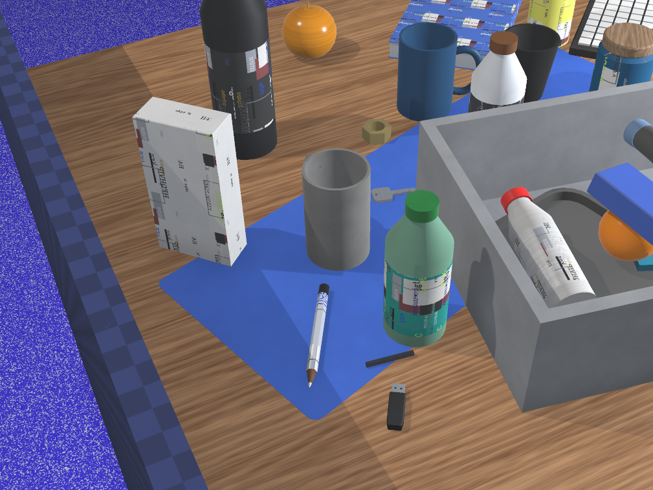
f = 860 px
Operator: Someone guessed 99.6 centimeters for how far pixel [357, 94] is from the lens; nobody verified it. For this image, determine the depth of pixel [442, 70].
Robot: 107.5 centimeters
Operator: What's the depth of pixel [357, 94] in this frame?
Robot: 117.5 centimeters
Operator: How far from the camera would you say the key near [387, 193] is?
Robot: 101.1 centimeters
